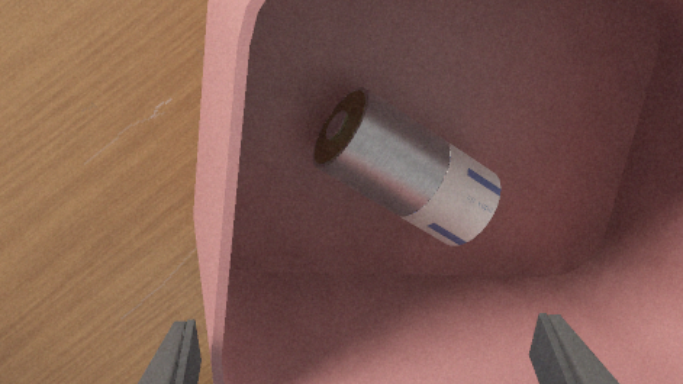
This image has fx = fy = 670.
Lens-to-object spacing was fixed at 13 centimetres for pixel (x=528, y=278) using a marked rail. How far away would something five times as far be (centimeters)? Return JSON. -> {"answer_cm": 65}
